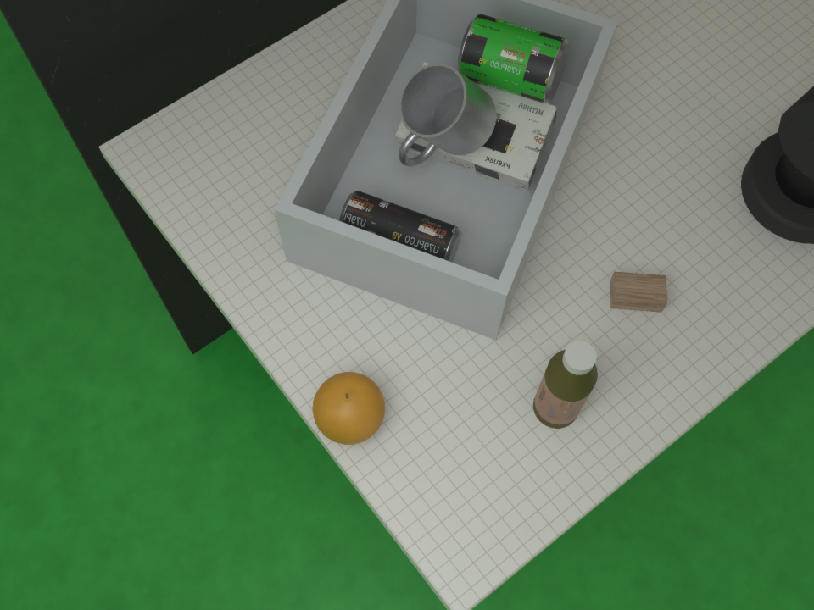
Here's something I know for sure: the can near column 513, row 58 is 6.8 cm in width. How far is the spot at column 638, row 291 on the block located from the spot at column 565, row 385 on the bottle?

I get 19.2 cm.

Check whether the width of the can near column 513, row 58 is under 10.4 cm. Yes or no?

Yes.

